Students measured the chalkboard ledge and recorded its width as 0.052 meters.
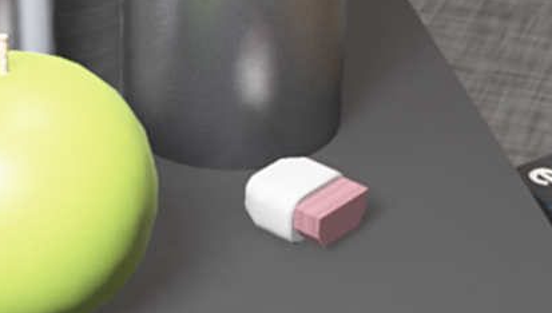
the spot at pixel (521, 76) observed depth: 1.1 meters
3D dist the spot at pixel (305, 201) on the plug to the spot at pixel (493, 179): 0.07 meters
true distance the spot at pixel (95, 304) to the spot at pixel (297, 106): 0.12 meters
